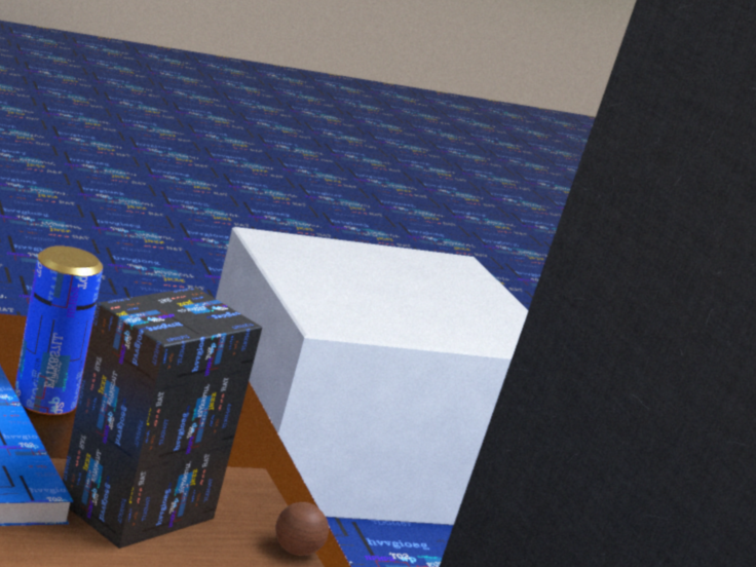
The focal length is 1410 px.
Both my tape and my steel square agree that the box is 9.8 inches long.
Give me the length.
9.8 inches

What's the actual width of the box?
Roughly 6 inches

